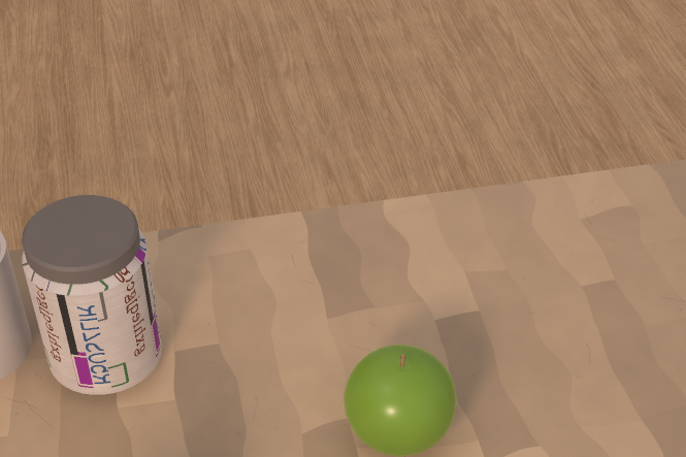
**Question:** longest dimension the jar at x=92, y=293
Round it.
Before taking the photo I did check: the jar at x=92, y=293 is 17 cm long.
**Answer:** 17 cm.

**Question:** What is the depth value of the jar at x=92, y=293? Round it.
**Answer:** 89 cm.

